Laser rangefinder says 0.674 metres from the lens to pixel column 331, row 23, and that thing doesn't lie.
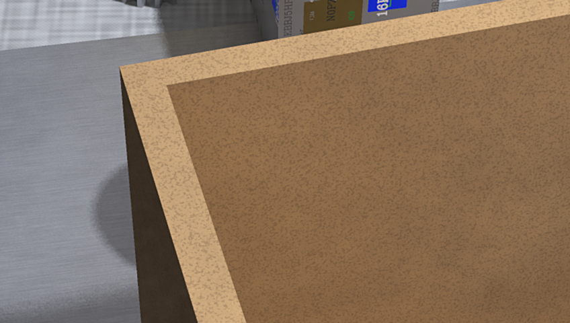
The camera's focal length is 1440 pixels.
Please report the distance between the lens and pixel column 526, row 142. 0.502 metres
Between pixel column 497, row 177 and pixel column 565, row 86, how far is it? 0.044 metres
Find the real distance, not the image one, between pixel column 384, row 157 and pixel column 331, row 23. 0.198 metres
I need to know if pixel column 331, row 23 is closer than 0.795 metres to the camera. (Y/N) Y
